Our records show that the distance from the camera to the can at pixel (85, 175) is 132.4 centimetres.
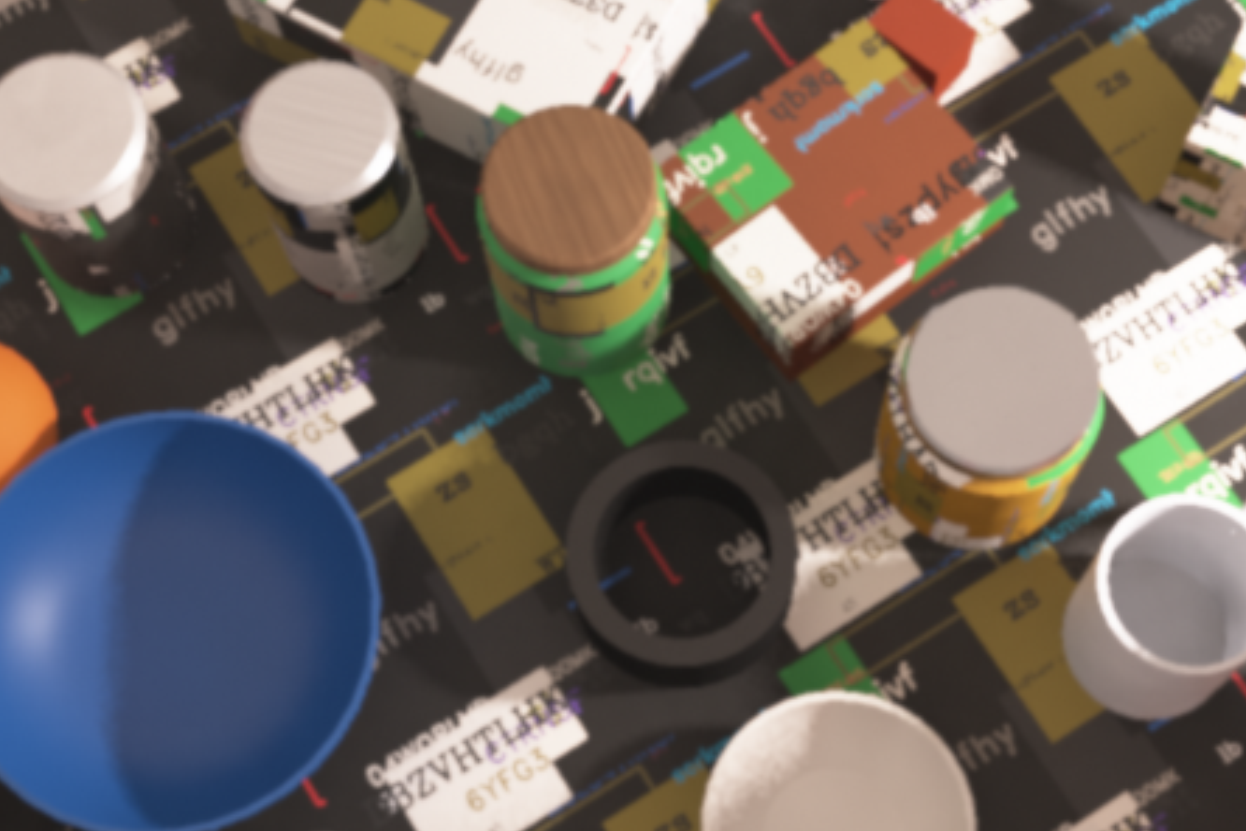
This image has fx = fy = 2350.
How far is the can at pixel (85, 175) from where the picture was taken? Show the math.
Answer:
Distance ≈ 132.4 cm, as given
No estimate is needed, so the answer is 132.4 cm.
